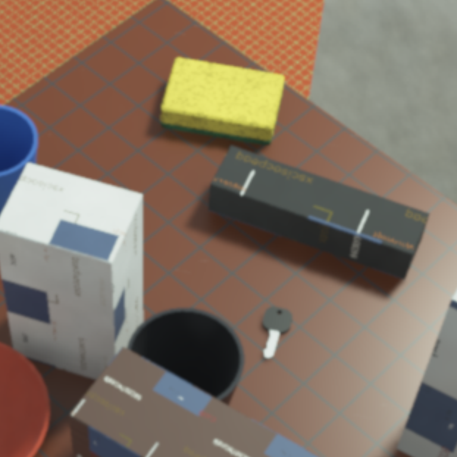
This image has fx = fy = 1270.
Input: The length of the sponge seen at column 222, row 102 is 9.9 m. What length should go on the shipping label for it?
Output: It looks closer to 9.9 centimetres, so I'd double-check that 9.9 m.
